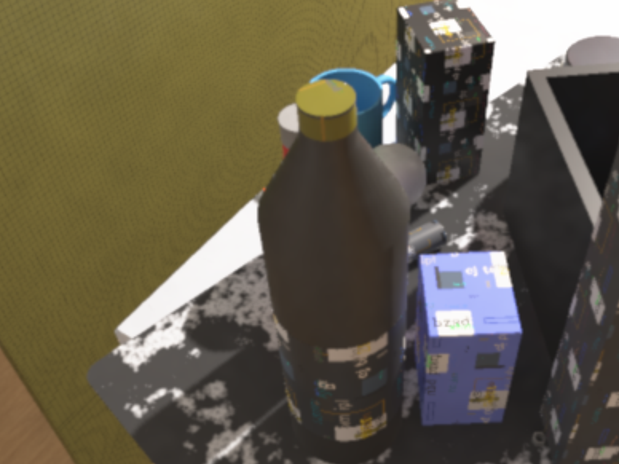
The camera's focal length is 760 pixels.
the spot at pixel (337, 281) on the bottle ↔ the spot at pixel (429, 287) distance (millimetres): 138
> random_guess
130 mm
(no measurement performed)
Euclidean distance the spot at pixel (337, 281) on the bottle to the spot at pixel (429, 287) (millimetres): 138
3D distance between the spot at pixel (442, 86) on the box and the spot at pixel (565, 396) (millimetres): 305
